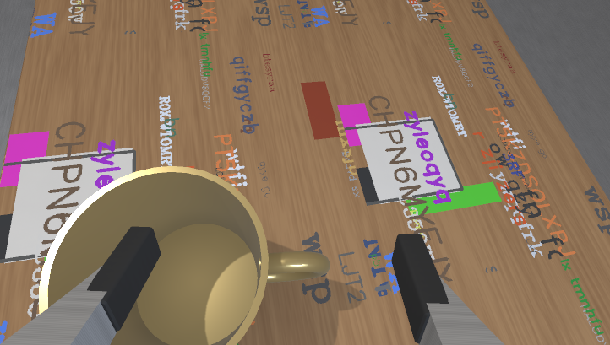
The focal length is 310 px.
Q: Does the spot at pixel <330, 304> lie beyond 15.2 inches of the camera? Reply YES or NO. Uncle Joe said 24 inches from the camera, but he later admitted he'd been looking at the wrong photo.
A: NO
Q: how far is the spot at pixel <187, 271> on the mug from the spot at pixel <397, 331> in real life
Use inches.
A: 6.1 inches
